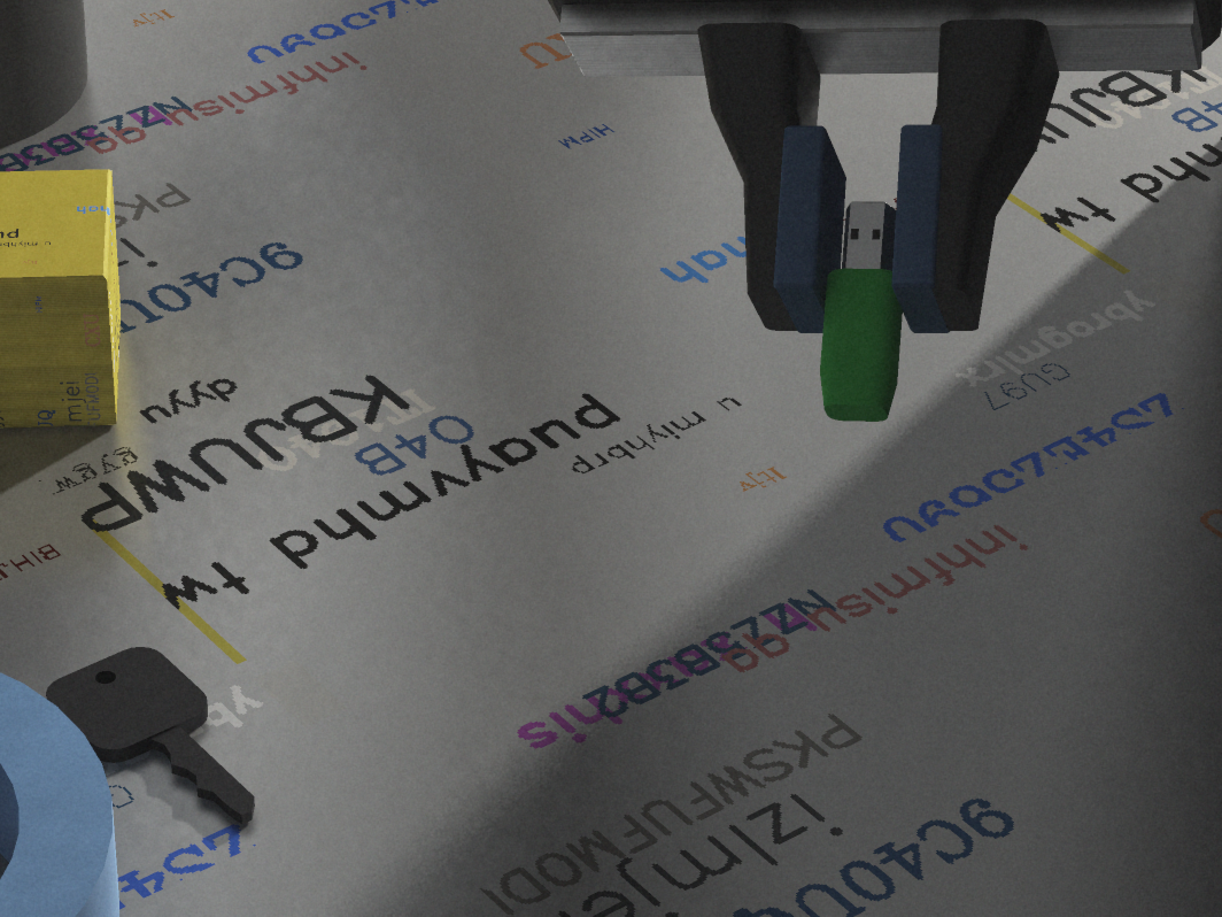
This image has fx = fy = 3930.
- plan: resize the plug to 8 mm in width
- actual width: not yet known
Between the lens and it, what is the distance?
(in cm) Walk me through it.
Real size ≈ 1.2 cm
Endpoints: (825, 308), (902, 314)
Apparent size = √((902 - 825)² + (314 - 308)²) = 77 px
Depth = focal length · real size / apparent size = 3930 · 1.2 / 77 = 61.2 cm
